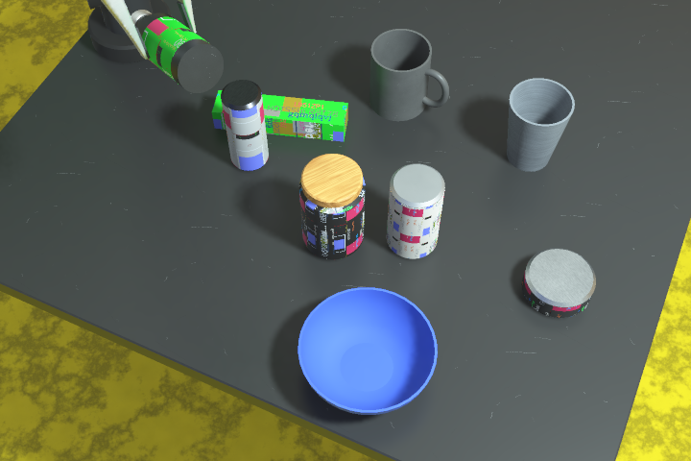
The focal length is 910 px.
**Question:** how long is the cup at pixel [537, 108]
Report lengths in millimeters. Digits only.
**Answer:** 124

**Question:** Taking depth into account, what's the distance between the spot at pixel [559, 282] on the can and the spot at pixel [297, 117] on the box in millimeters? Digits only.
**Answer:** 421

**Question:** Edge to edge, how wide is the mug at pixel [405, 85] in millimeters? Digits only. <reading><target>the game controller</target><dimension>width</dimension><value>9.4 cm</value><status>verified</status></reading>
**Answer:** 94

